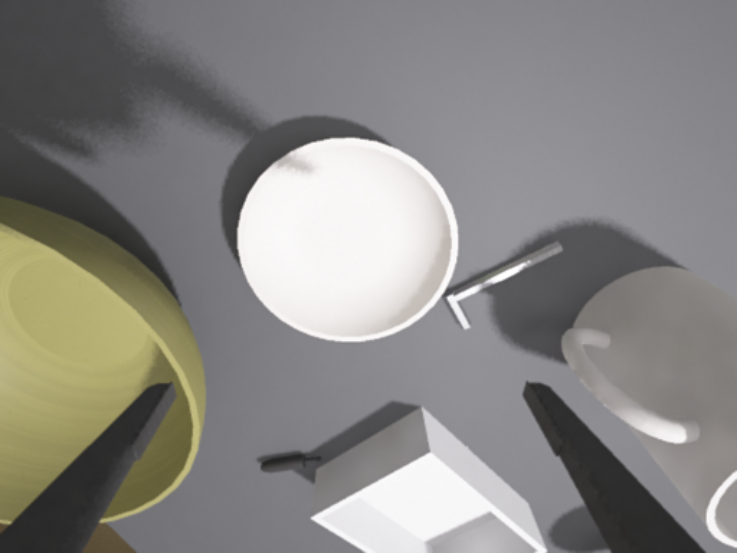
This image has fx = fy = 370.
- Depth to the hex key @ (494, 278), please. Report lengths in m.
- 0.218 m.
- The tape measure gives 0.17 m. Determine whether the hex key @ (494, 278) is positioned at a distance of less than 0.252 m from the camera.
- Yes.
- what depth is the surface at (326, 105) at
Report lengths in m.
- 0.139 m.
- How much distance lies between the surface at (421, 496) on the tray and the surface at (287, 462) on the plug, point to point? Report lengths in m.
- 0.096 m.
